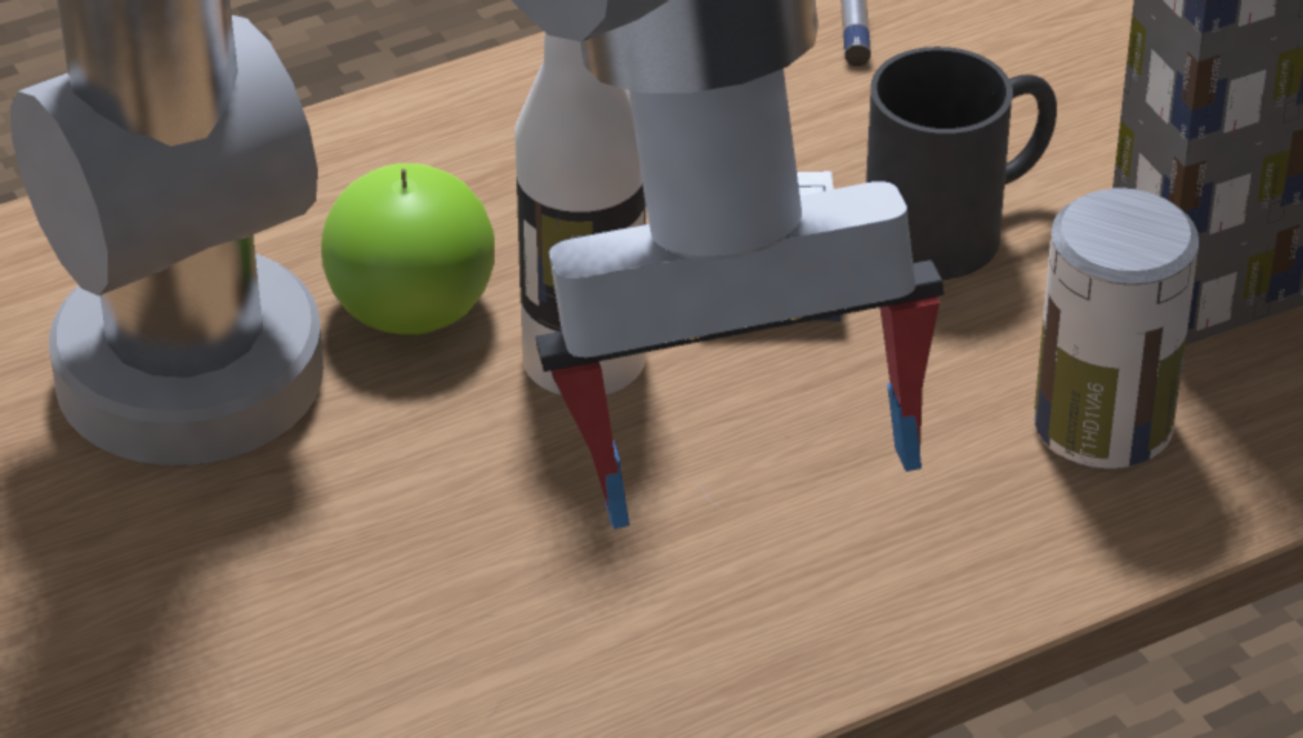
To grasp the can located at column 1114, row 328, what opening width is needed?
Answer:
about 0.06 m
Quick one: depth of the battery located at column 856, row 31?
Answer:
about 1.88 m
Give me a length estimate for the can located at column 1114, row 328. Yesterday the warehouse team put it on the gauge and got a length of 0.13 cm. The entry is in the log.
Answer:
I think there's been a mix-up: it looks like 0.13 m, not 0.13 cm.
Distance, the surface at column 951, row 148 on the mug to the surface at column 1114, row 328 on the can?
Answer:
about 0.15 m
